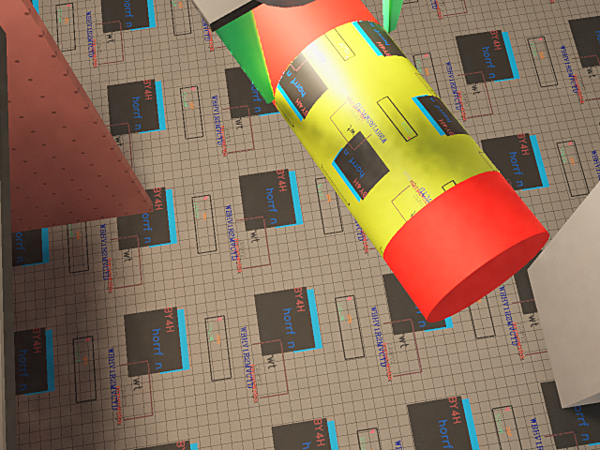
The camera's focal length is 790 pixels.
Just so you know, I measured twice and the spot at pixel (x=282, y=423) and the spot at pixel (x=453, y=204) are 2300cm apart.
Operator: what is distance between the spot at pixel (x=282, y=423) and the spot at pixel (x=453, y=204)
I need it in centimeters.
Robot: It looks closer to 112.4cm, so I'd double-check that 2300cm.
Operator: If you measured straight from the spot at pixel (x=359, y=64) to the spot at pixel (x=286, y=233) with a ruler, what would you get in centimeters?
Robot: 115cm
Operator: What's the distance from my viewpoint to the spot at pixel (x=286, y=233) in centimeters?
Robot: 155.6cm
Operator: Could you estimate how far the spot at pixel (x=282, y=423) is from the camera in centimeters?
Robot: 143.5cm
